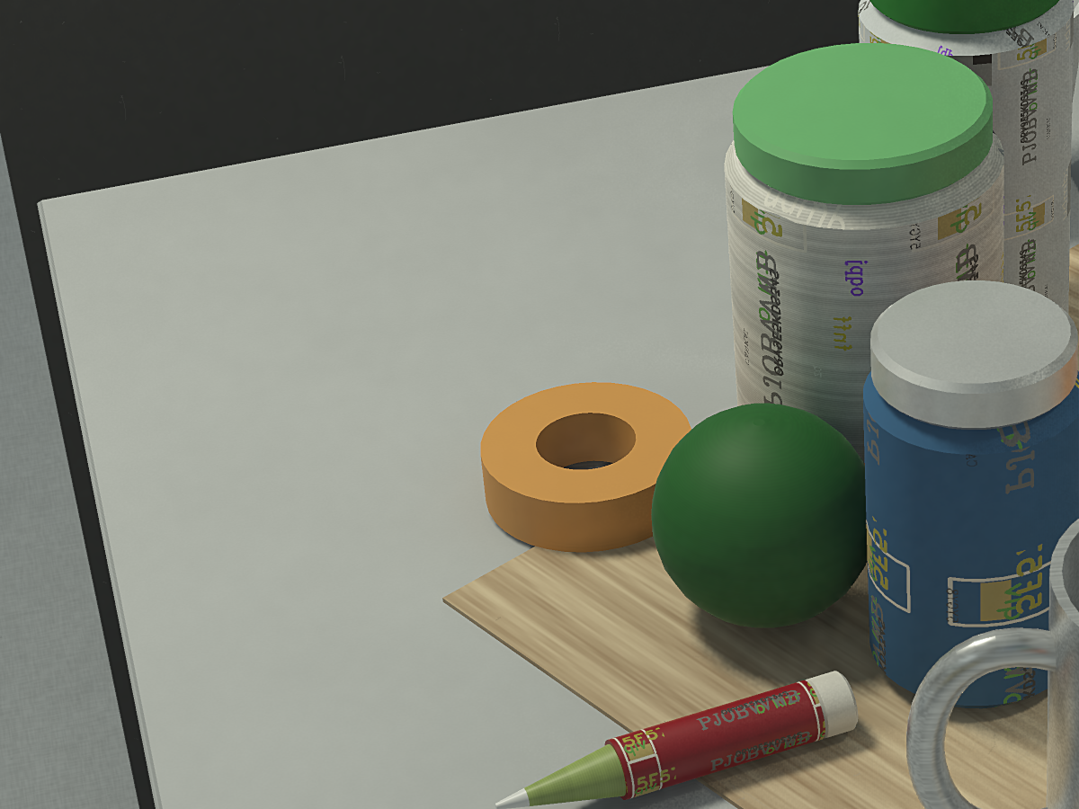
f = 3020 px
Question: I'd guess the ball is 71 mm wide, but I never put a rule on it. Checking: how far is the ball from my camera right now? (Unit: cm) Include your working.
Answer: Physical size ≈ 6.2 cm
Opposite edges: (652, 518), (865, 512)
Size in pixels = √((865 - 652)² + (518 - 512)²) = 213 px
Depth = focal length × physical size / size in pixels = 3020 × 6.2 / 213 = 87.9 cm
